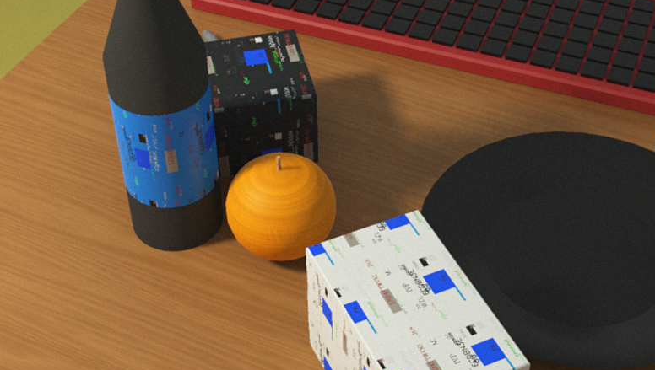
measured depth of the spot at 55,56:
91 cm
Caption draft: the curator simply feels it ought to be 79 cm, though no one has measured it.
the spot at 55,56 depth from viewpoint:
91 cm
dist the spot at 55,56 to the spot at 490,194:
36 cm
